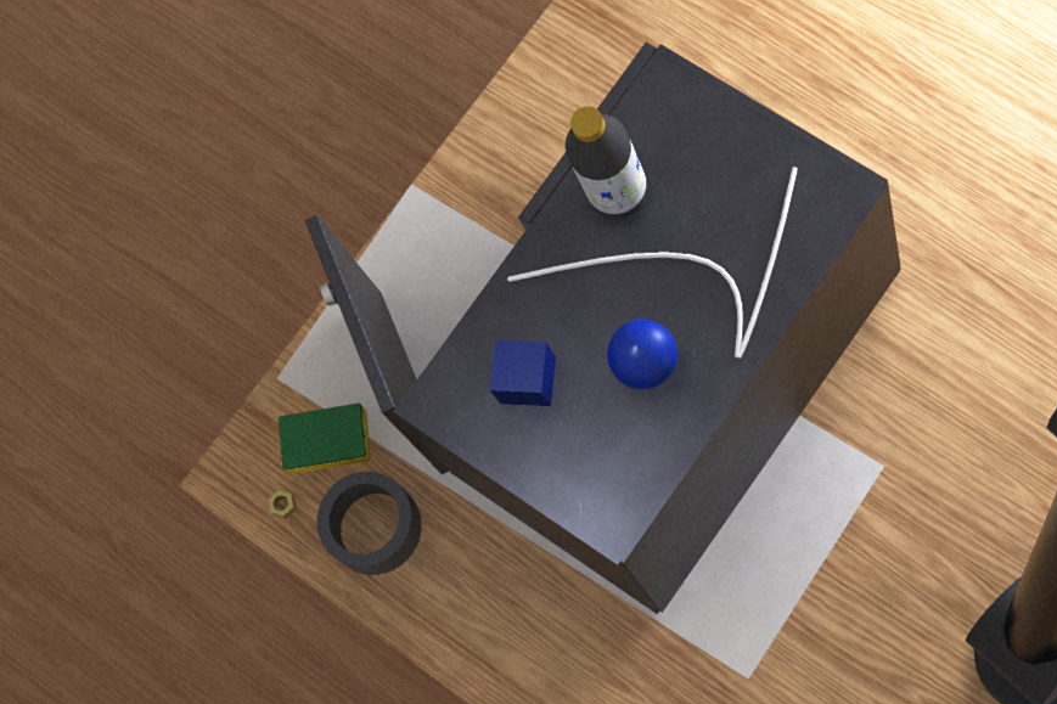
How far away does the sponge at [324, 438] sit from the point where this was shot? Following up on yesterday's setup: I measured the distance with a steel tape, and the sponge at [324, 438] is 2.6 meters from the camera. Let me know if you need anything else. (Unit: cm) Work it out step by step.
Depth = 260.0 cm (as stated)
There's nothing to calculate: the depth is 260.0 cm.
